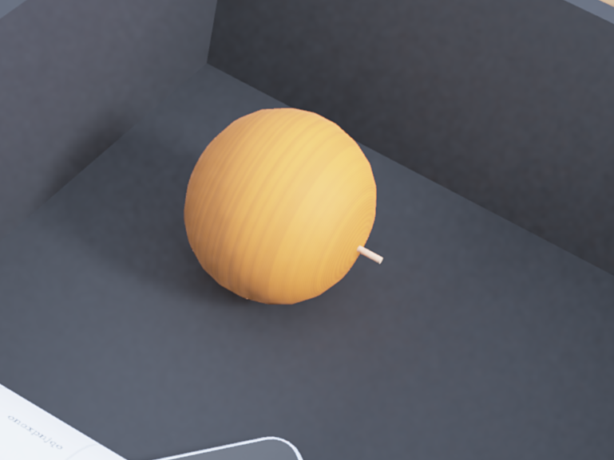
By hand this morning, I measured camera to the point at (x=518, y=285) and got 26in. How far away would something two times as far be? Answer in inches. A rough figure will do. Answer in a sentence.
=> It works out to 52in.
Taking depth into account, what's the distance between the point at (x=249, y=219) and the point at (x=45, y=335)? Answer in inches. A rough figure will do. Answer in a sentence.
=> Going straight from the point at (x=249, y=219) to the point at (x=45, y=335) covers 4in.
